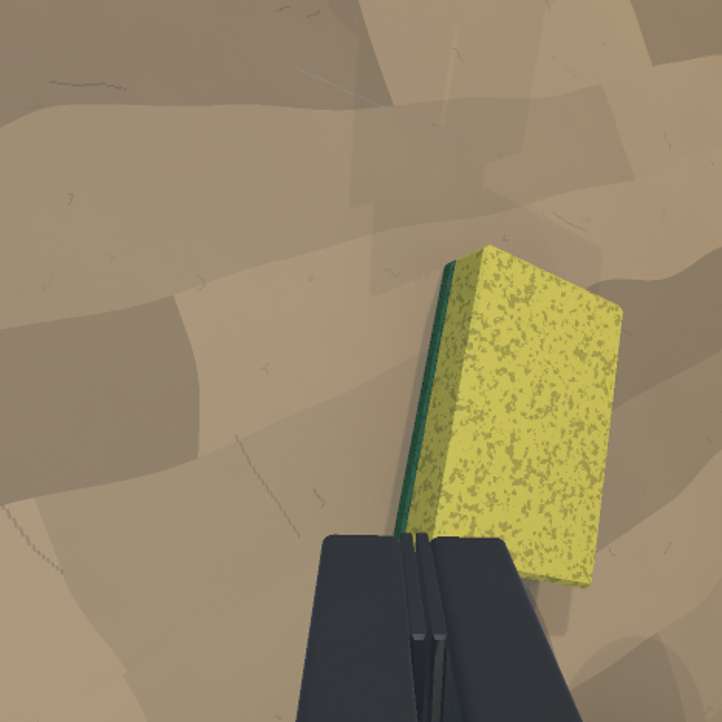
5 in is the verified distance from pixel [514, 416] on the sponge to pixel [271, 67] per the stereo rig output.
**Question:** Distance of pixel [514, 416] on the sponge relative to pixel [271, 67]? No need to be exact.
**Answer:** It's 5 in.

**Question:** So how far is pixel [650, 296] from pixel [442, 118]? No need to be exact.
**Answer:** I get 5 in.

